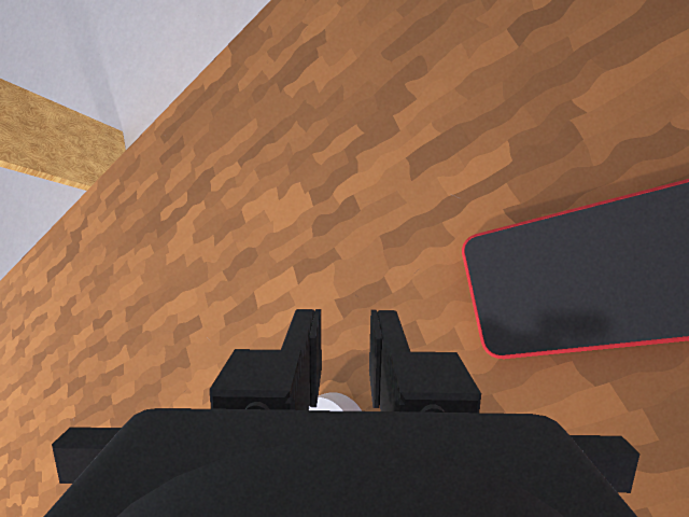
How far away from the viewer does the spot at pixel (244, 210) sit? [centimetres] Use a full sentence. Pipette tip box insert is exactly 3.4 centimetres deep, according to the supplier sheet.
Relative to the camera, the spot at pixel (244, 210) sits at a depth of 32.5 centimetres.
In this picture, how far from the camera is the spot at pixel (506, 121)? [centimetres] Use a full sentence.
Along the camera's viewing axis, the spot at pixel (506, 121) is 22.1 centimetres out.
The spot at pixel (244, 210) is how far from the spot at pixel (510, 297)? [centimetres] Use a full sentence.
A straight line from the spot at pixel (510, 297) to the spot at pixel (244, 210) would be 22.9 centimetres long.
